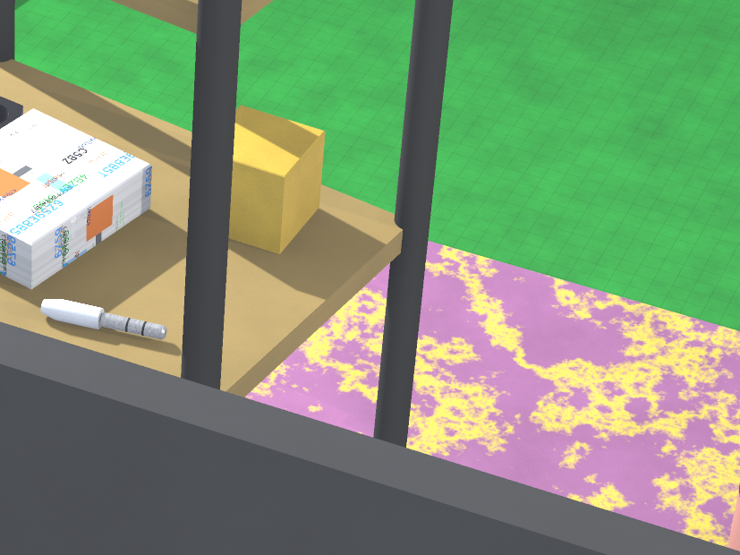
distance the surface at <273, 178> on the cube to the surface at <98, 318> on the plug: 11 cm
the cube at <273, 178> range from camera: 134 cm
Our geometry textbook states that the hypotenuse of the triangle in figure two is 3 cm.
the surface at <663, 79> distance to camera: 348 cm
